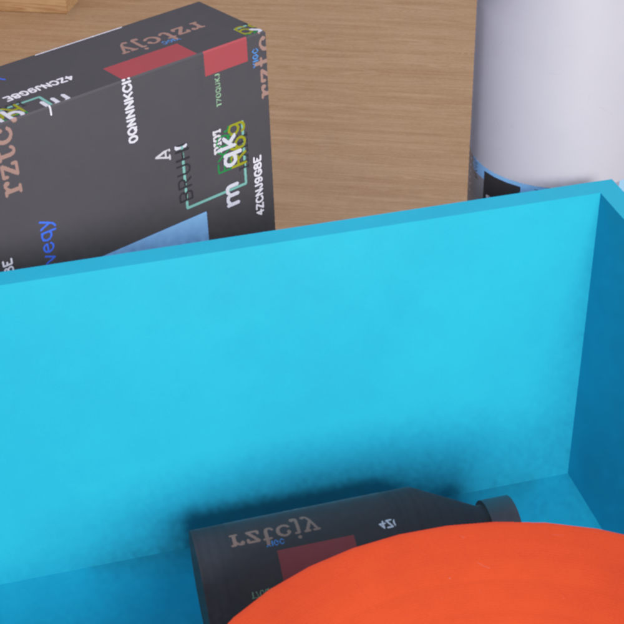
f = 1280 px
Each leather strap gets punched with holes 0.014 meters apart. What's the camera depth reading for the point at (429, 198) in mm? 2243 millimetres
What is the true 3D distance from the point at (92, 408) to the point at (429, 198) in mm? 1720 millimetres
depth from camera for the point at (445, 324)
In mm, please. 589 millimetres
